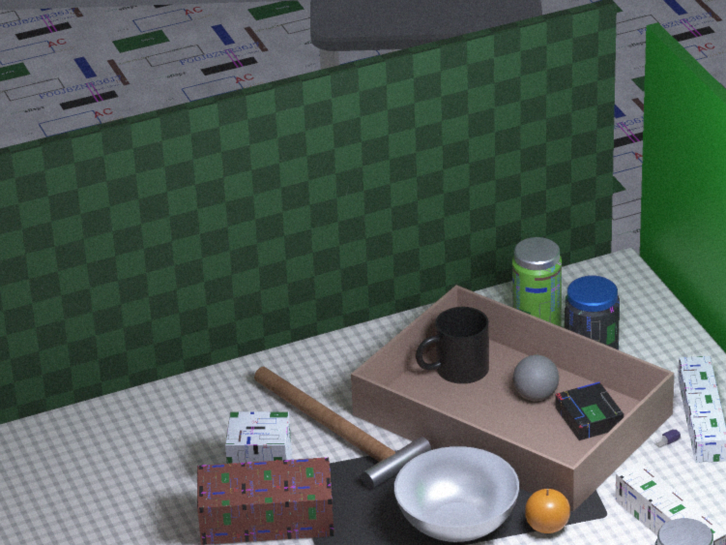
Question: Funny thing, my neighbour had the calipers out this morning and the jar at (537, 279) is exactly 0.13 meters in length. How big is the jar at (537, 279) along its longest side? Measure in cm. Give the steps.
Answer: Physical size = 13.0 cm (given)
So the length is 13.0 cm.
